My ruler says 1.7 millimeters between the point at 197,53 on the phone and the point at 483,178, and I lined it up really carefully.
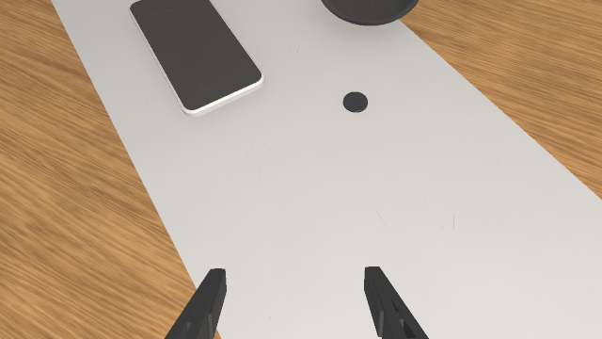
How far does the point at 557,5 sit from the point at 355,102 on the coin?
222 millimeters.
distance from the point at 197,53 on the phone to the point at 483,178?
It looks closer to 240 millimeters, so I'd double-check that 1.7 millimeters.
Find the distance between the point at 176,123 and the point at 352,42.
162 millimeters.
